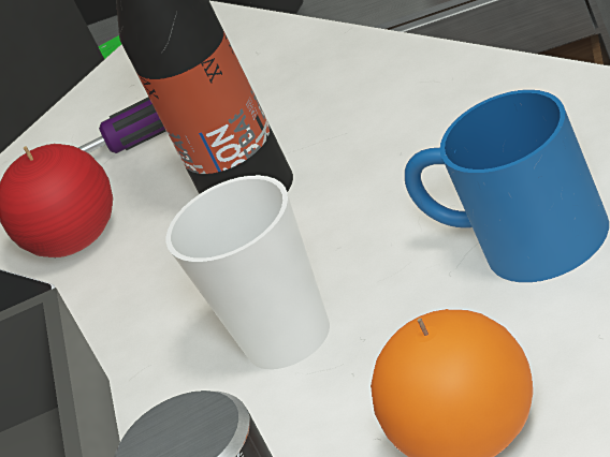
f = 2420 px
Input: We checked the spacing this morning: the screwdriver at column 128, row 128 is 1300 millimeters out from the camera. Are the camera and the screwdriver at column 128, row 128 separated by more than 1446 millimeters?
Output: no
